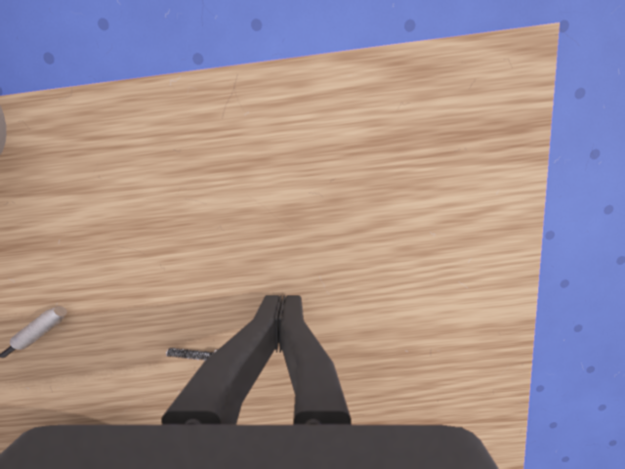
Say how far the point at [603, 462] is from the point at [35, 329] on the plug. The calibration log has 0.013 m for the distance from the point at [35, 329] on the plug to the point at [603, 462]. It looks closer to 0.408 m, so I'd double-check that 0.013 m.
